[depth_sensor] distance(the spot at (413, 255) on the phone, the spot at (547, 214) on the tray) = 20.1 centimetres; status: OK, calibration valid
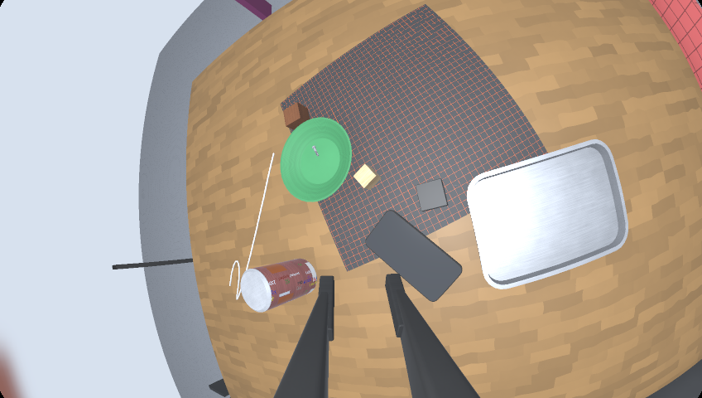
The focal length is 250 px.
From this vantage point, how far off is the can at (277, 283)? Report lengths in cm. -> 32.7
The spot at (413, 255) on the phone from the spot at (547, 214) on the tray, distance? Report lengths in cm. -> 20.1
